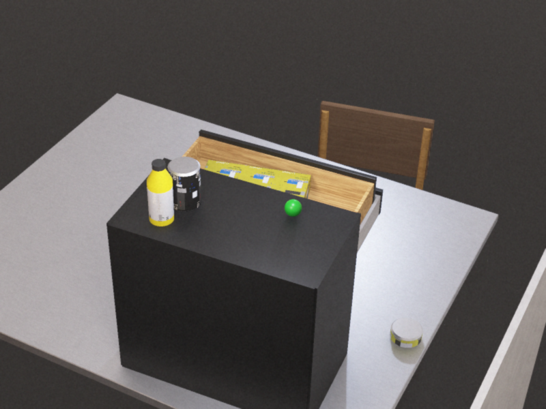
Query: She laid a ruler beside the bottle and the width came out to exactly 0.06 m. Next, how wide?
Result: You said it's 0.06 m.
